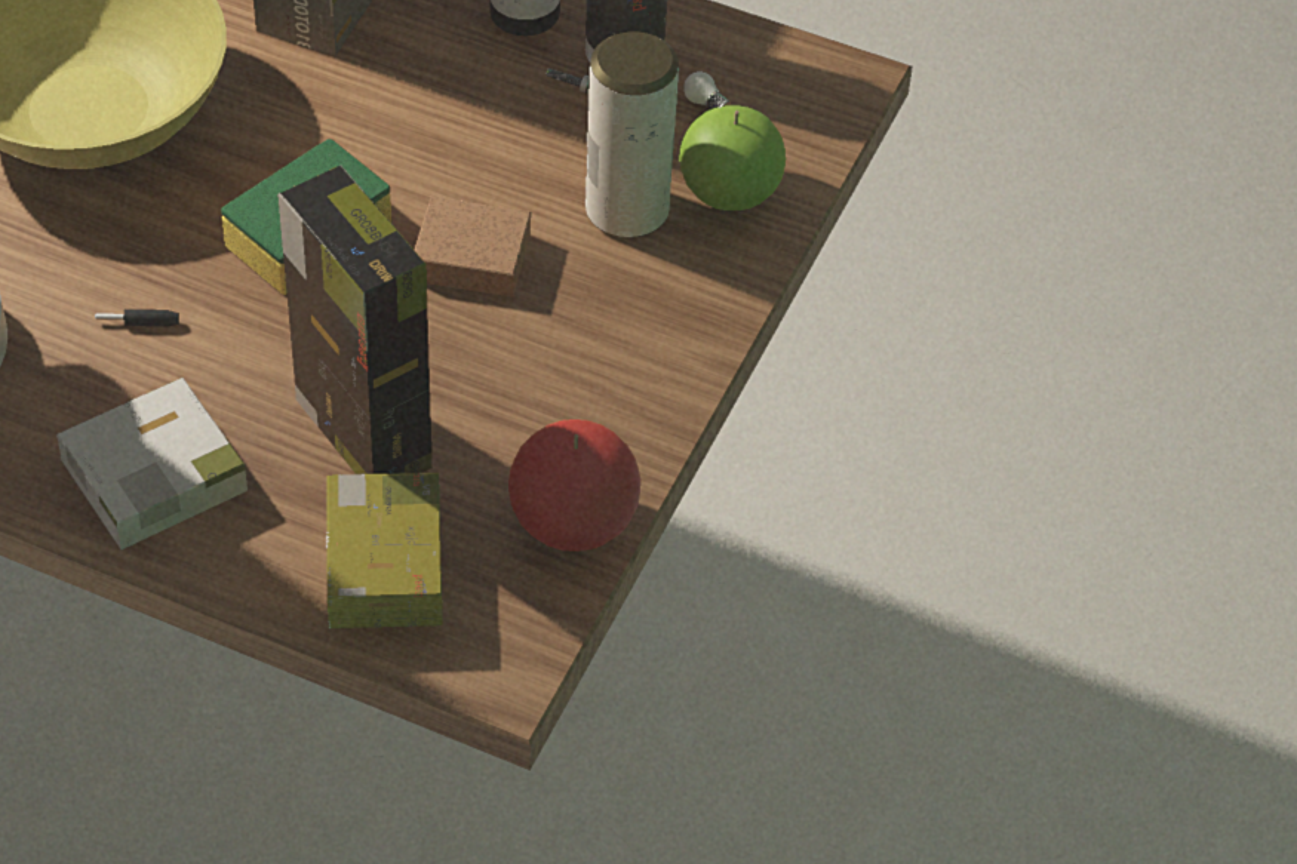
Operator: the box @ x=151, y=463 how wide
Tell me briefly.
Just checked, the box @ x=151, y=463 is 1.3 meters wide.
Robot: 1.3 meters can't be right. It looks like about 0.09 meters.
